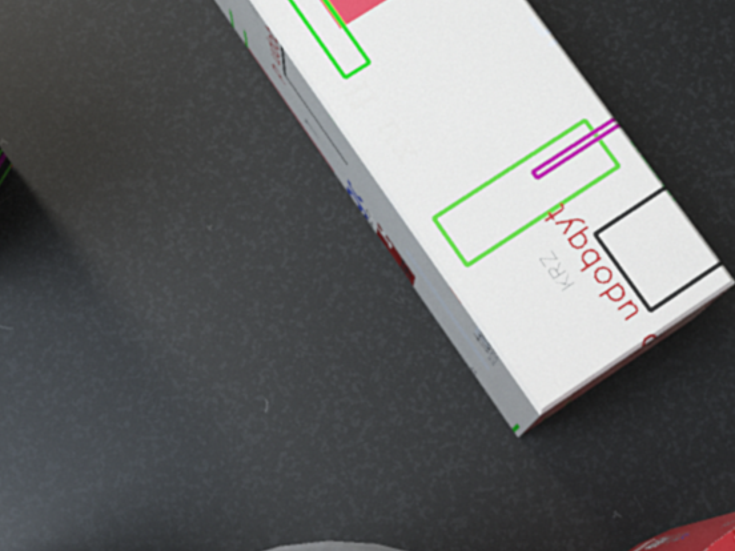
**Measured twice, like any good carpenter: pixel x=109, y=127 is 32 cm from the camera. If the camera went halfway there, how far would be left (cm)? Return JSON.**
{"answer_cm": 16}

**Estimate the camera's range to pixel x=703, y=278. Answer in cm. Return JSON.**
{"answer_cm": 27.8}

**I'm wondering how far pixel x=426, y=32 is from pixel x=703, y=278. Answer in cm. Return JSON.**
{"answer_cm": 7.2}

